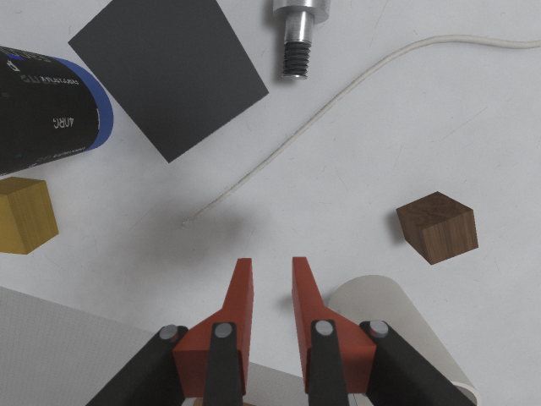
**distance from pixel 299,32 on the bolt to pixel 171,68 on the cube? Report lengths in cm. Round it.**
7 centimetres

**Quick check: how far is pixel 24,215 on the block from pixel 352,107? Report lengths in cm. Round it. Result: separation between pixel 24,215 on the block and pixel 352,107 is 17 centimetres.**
17 centimetres

